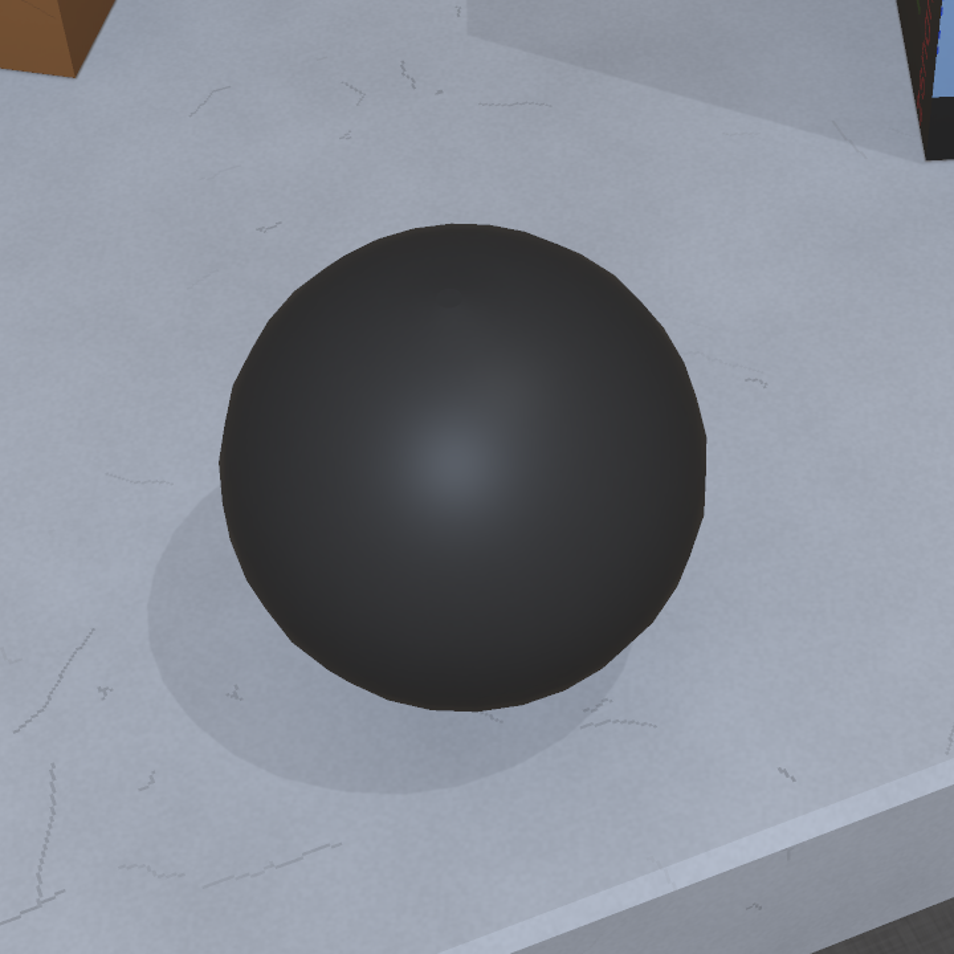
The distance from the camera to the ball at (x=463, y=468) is 25.4 cm.
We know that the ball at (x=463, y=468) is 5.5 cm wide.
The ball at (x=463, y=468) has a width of 5.5 cm.
